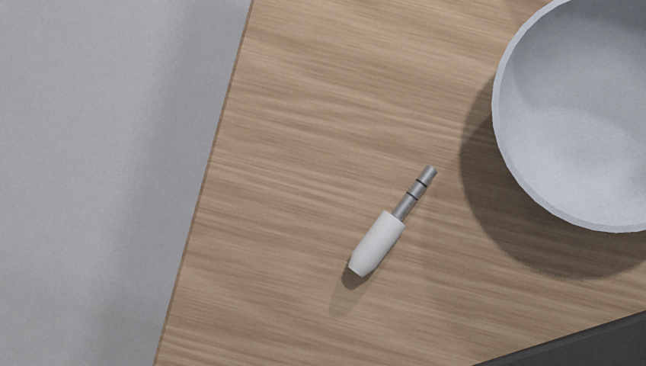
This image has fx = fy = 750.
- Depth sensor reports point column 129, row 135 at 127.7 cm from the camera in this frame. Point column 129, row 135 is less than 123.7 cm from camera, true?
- no
